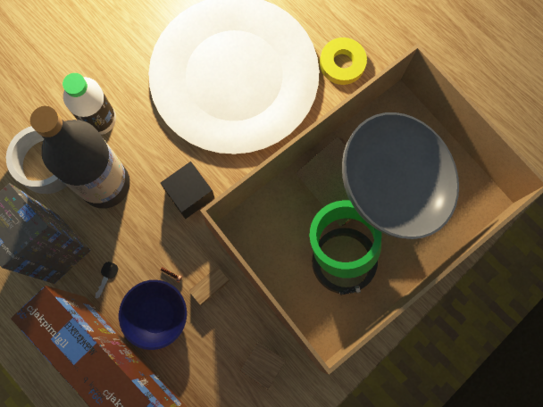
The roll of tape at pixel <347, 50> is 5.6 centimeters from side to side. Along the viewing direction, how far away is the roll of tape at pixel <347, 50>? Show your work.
True span ≈ 5.6 cm (your figure)
Opposite edges: (320, 61), (366, 61)
Span in the image = 366 - 320 = 46 px
Focal length ≈ 680 px
Distance = focal length · true span / span in the image = 680 · 5.6 / 46 = 82.8 cm
